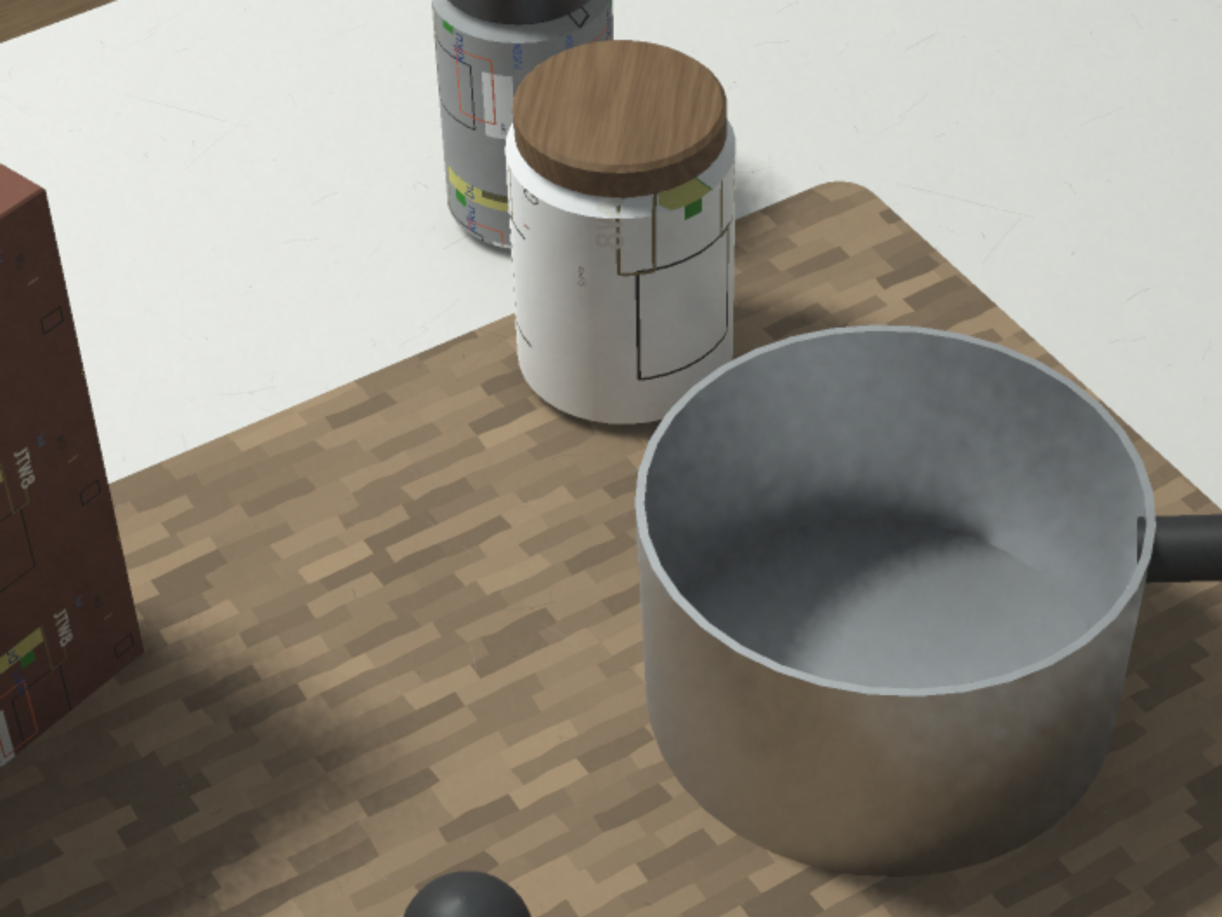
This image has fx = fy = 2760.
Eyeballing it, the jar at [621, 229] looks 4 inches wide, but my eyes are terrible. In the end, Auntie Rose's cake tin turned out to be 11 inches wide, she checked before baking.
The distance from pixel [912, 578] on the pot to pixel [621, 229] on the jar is 6 inches.
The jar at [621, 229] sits 39 inches from the camera.
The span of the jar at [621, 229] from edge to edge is 3 inches.
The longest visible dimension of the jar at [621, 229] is 6 inches.
